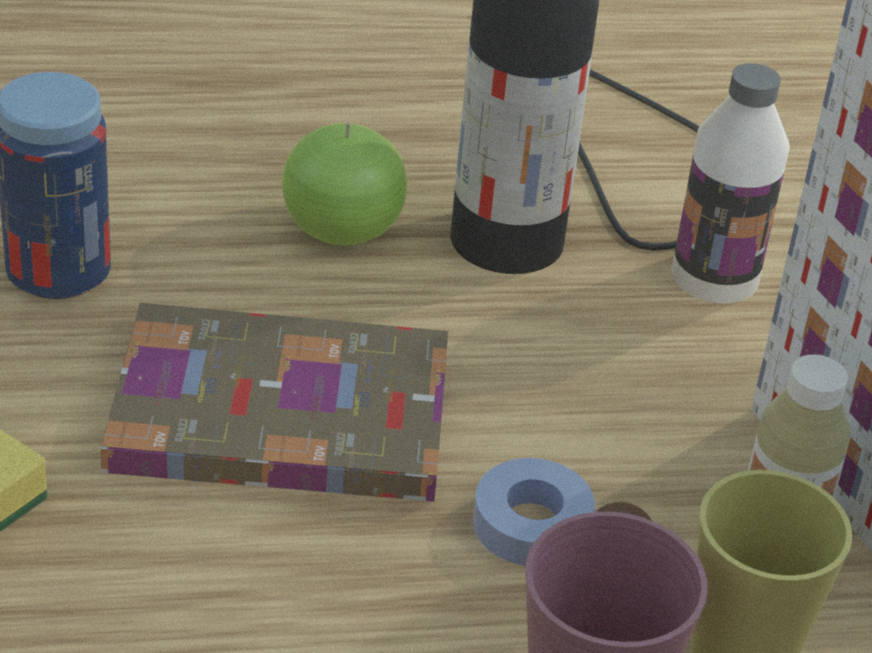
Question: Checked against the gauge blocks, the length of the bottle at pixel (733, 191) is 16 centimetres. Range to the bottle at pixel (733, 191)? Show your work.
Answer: Physical size = 16.0 cm (your figure)
Opposite edges: (711, 301), (758, 64)
Size in pixels = √((758 − 711)² + (301 − 64)²) = 242 px
Focal length ≈ 1990 px
Depth = focal length × physical size ÷ size in pixels = 1990 × 16.0 ÷ 242 = 131.6 cm
